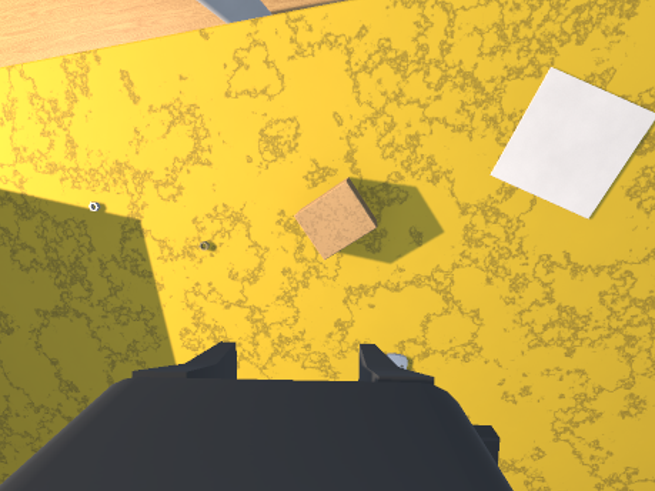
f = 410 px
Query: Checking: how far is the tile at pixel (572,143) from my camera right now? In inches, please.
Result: 15.3 in
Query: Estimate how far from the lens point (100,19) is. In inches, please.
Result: 46.9 in
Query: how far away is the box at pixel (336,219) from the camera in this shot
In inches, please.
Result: 15.5 in
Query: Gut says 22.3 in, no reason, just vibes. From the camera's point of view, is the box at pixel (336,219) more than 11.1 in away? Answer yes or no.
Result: yes
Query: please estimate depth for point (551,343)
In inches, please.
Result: 17.4 in
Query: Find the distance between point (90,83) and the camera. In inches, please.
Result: 16.7 in
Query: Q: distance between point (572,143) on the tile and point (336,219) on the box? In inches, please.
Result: 9.1 in
